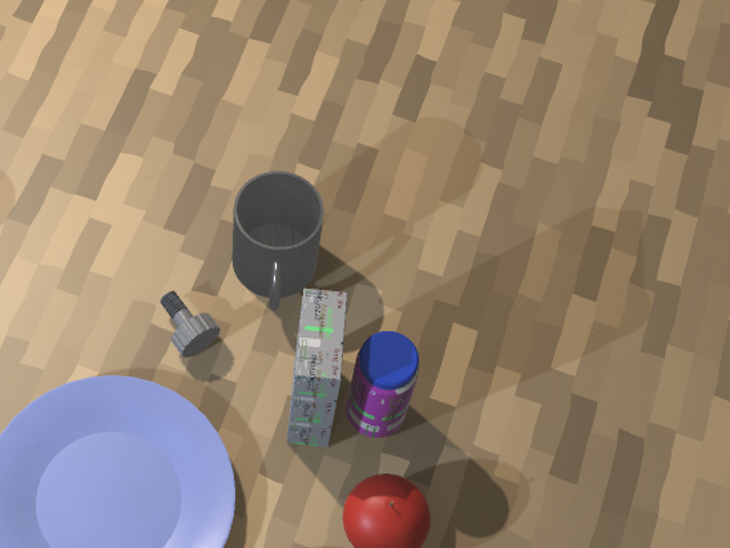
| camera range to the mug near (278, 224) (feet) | 5.3 |
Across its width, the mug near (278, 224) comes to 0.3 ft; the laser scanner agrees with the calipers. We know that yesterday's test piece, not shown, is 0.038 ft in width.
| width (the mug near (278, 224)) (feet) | 0.3 |
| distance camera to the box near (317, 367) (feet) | 4.7 |
